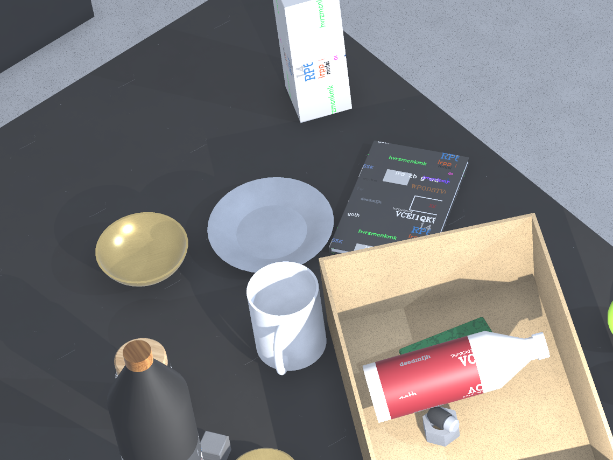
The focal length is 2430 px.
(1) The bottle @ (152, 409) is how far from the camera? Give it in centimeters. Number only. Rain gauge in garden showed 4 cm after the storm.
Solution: 255
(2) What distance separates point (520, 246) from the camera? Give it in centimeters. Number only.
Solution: 289
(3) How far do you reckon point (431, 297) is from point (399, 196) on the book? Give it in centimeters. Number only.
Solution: 17
